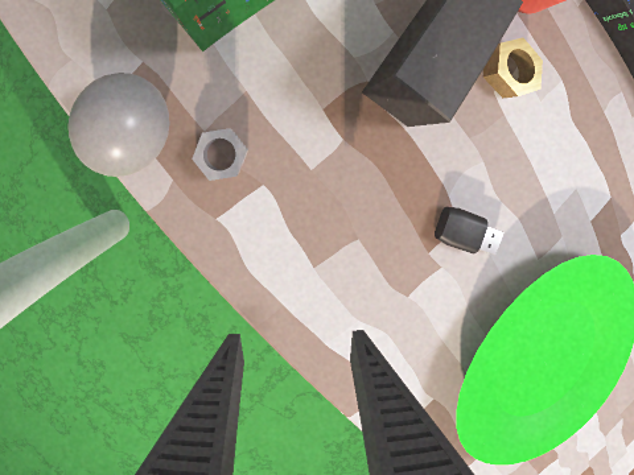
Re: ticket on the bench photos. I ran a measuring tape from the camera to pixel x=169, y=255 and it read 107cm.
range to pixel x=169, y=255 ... 107cm
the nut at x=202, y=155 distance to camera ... 15cm
